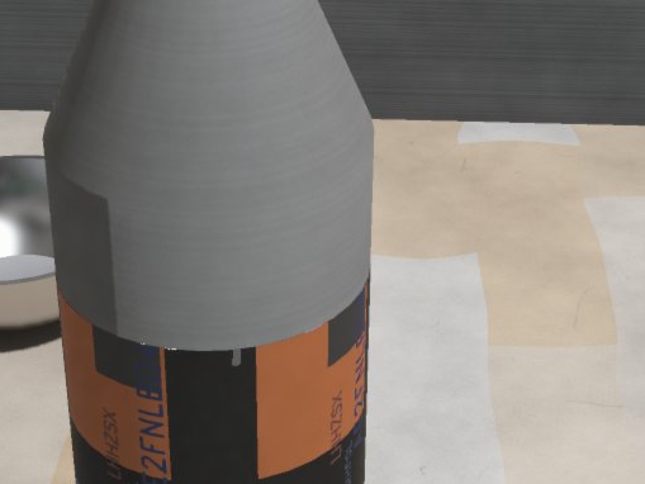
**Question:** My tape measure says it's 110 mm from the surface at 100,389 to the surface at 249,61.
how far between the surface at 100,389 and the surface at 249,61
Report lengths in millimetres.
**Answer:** 110

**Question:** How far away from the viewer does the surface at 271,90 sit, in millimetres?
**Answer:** 393

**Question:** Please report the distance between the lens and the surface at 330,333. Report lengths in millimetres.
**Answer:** 431

